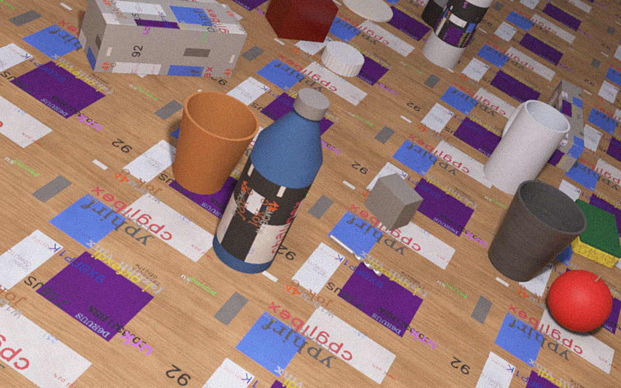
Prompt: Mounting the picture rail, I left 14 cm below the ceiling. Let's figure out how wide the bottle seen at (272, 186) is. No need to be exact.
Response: ~6 cm

